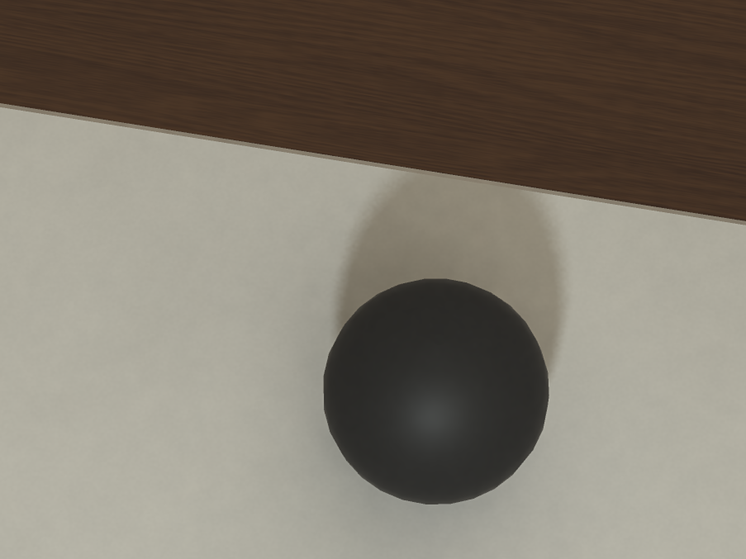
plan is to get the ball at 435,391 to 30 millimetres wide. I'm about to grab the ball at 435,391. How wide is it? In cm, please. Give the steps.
Depth ≈ 62.7 cm
Edges: (324, 391), (548, 391)
Size in the image = 548 - 324 = 224 px
Focal length ≈ 3600 px
Actual size = depth · size in the image / focal length = 62.7 · 224 / 3600 = 3.9 cm
